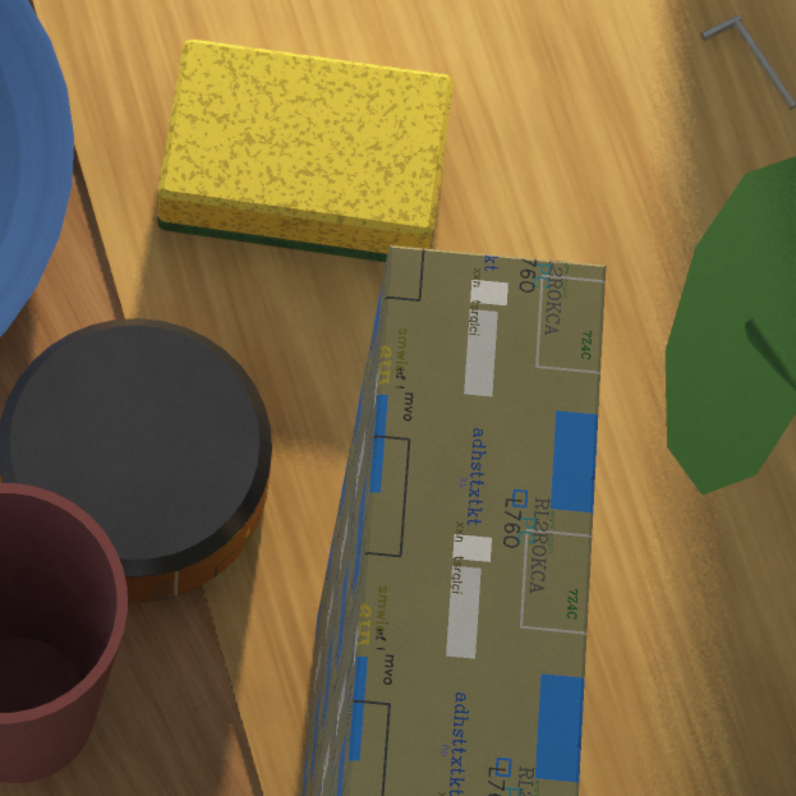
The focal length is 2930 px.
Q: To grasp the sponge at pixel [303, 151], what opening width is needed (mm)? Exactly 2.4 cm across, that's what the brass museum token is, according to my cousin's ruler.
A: Around 63 mm
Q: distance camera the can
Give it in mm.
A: Around 902 mm
